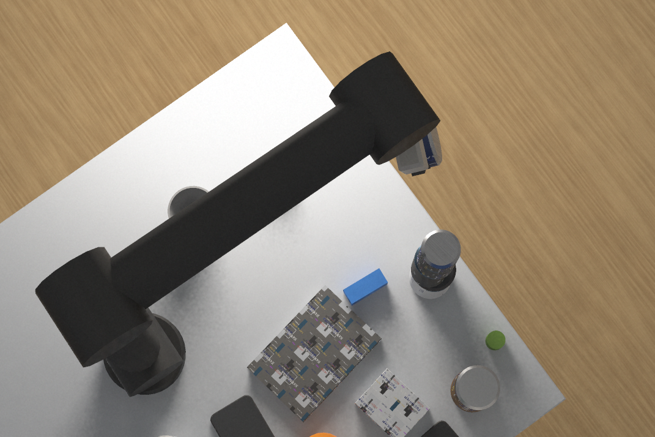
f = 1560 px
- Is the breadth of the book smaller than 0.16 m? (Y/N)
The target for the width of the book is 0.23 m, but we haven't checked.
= Y
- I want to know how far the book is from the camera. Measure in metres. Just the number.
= 2.43
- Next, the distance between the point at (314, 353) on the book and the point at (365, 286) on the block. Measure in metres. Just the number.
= 0.13
